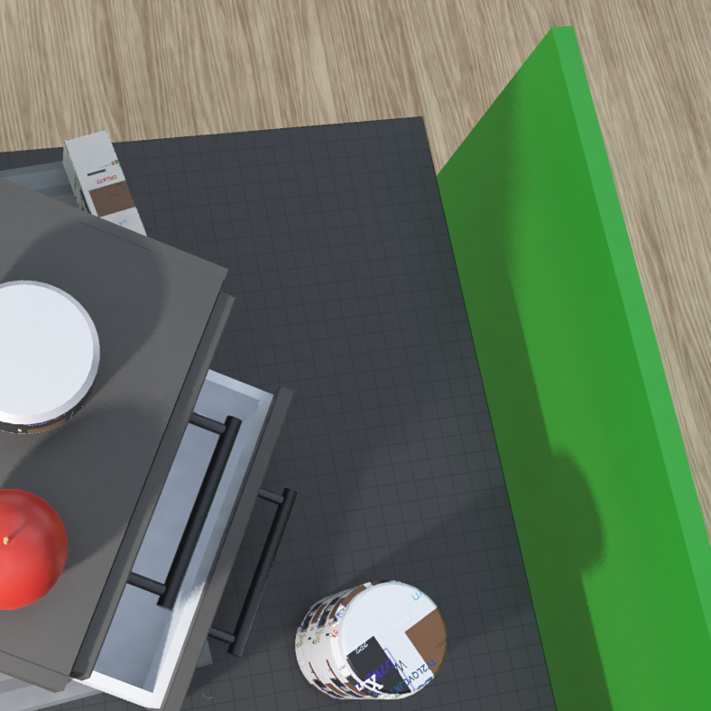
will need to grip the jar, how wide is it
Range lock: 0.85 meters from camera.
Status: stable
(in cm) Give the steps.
Distance ≈ 85.0 cm (as stated)
Opposite edges: (371, 581), (371, 698)
Size in pixels = 698 − 581 = 117 px
Focal length ≈ 1210 px
True size = distance × size in pixels ÷ focal length = 85.0 × 117 ÷ 1210 = 8.2 cm
